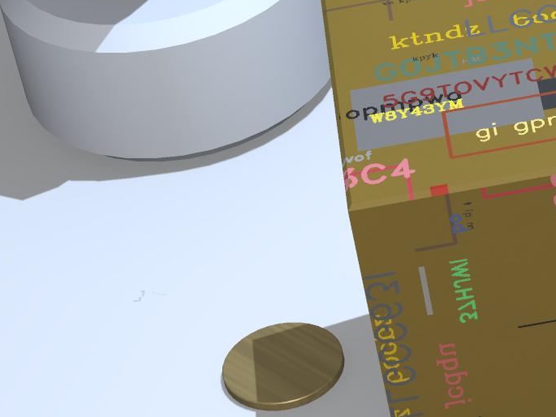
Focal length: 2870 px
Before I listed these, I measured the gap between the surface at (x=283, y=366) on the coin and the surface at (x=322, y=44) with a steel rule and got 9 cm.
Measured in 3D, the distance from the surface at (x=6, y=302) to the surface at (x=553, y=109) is 15 cm.
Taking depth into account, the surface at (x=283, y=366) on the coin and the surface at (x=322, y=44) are 9 cm apart.
